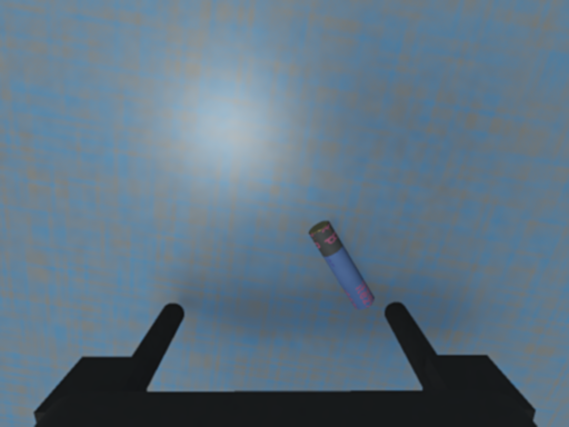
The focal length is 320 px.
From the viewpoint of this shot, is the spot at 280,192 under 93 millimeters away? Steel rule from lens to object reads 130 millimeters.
no
